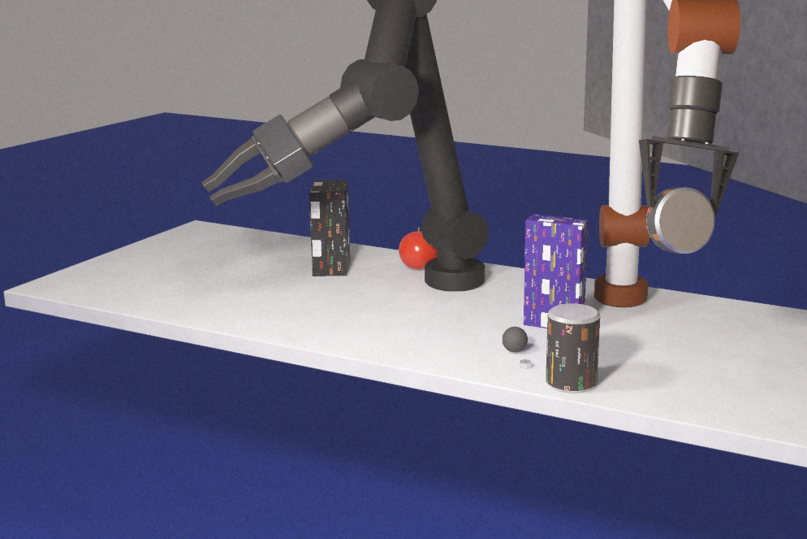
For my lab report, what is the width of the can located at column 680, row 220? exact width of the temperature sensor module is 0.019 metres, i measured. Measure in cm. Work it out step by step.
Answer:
Depth: about 135.1 cm
Edge pixels: (646, 220), (714, 220)
Span in pixels = 714 - 646 = 68 px
Focal length: about 1050 px
Actual span = depth * span in pixels / focal length = 135.1 * 68 / 1050 = 8.7 cm
